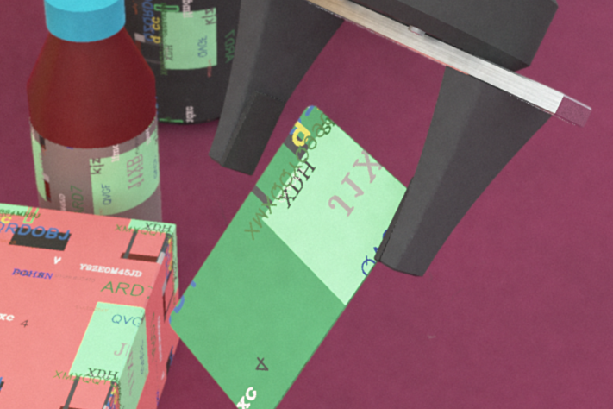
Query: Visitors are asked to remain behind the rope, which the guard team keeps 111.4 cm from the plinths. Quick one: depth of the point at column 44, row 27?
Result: 76.7 cm
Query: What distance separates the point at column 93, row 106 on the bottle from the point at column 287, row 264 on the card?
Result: 13.9 cm
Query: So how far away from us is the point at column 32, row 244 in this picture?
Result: 53 cm
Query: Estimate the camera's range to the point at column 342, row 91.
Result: 72.4 cm
